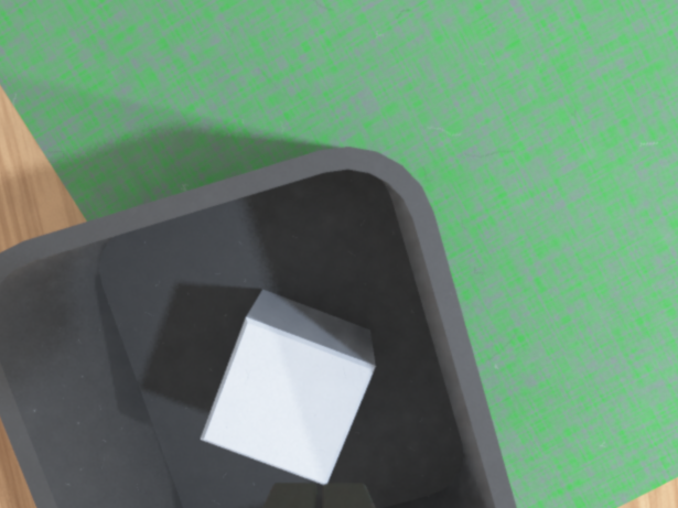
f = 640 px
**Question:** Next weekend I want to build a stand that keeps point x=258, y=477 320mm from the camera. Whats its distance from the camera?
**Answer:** 255mm

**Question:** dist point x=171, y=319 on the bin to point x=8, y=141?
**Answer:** 90mm

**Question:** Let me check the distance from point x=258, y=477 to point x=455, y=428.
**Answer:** 81mm

